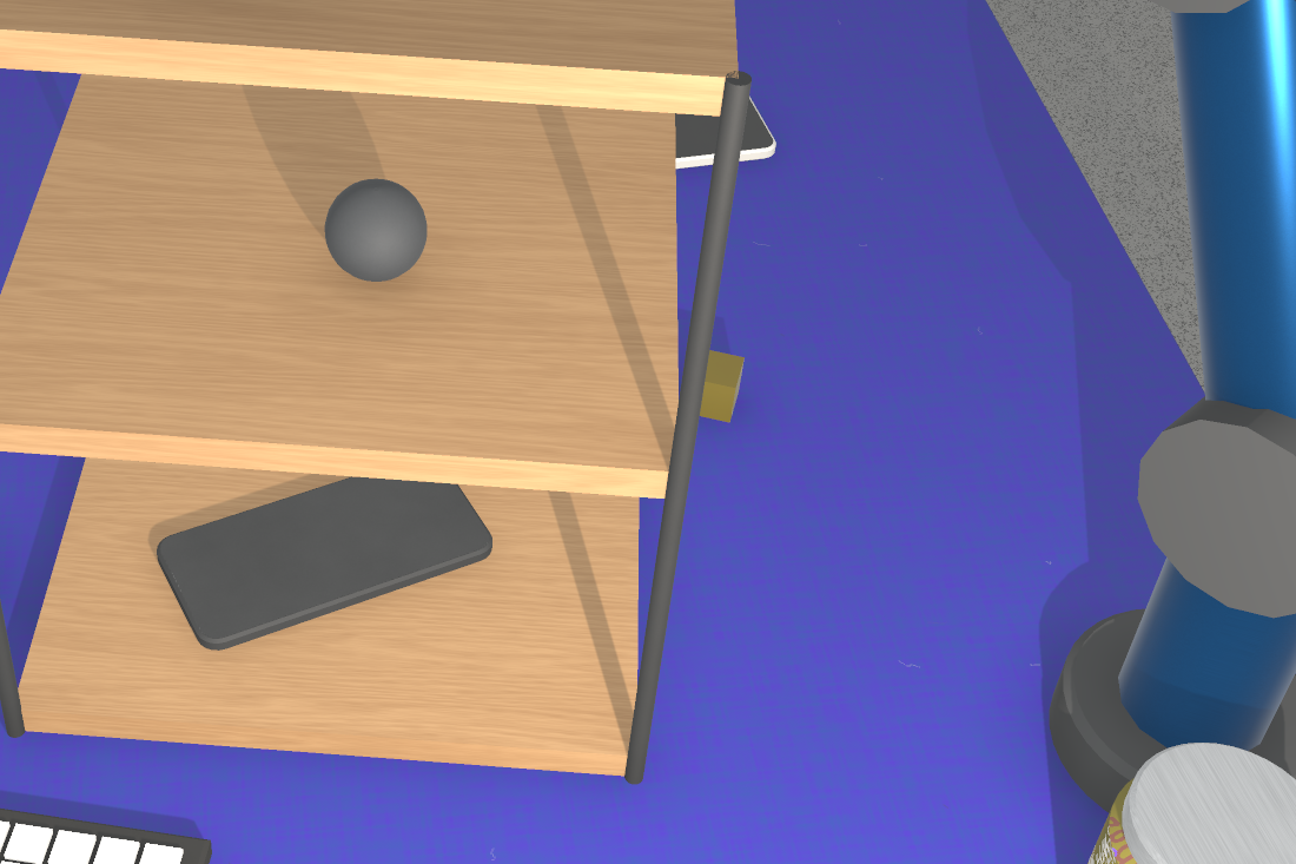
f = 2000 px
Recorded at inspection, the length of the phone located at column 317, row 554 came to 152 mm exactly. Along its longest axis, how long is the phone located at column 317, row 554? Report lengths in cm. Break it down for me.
Real size ≈ 15.2 cm (given)
There's nothing to calculate: the length is 15.2 cm.
